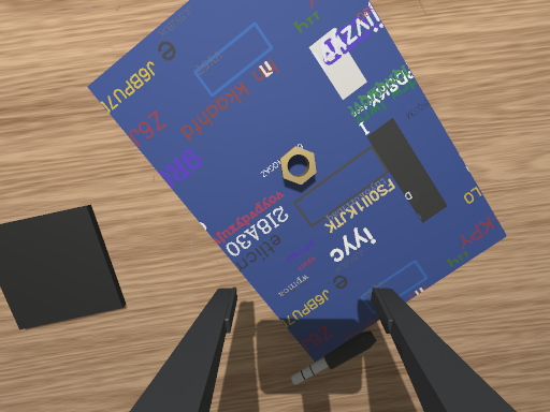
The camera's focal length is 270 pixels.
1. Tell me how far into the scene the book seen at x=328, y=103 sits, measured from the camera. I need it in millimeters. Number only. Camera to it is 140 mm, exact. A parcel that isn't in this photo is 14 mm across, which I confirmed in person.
140
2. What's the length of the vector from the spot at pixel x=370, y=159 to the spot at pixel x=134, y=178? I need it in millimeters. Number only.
134
